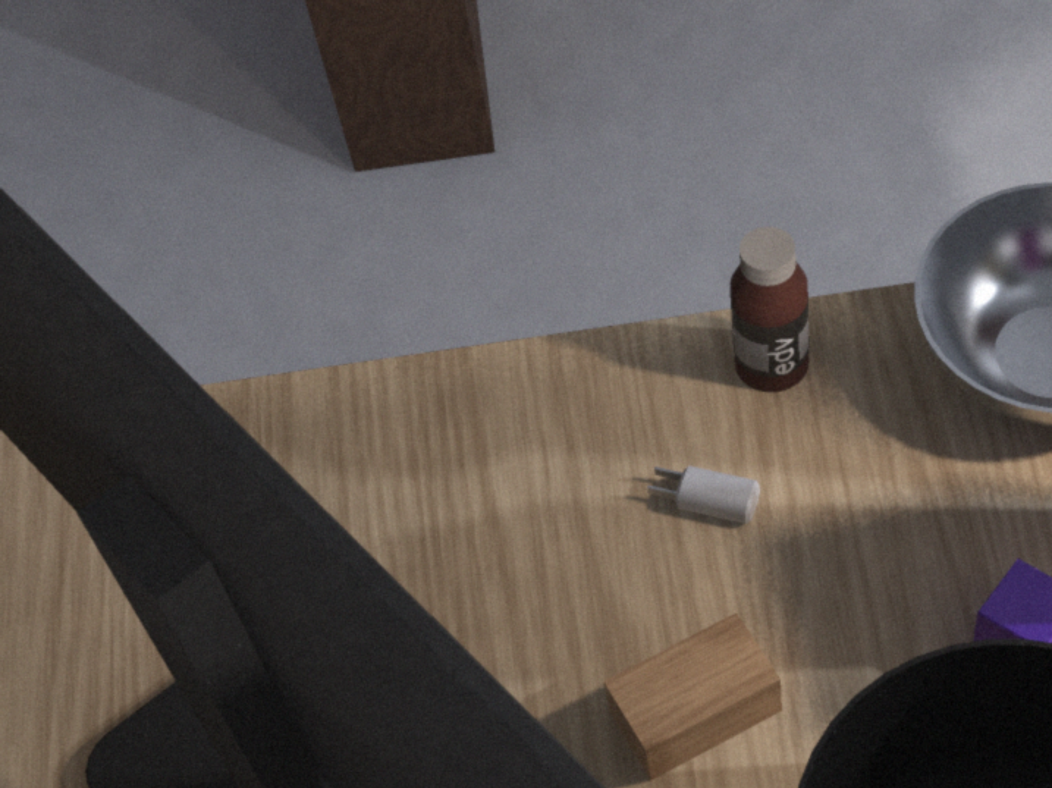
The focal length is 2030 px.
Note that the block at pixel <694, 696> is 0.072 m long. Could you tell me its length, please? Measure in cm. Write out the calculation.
Real size: about 7.2 cm, as given
No estimate is needed, so the answer is 7.2 cm.
